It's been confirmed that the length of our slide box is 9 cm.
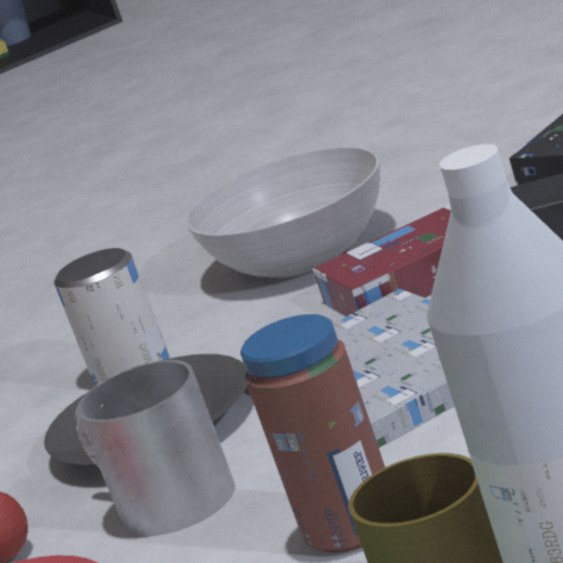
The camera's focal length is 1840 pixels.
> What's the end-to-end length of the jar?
16 cm
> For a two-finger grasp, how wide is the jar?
7 cm
